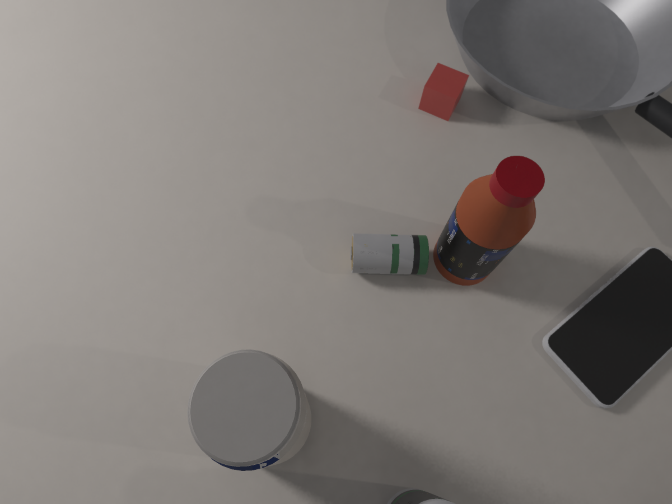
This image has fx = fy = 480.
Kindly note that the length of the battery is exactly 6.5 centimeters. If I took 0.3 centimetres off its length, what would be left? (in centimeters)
That would be 6.2 centimetres.
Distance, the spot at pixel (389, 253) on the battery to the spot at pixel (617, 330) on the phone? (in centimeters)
I get 20.3 centimetres.
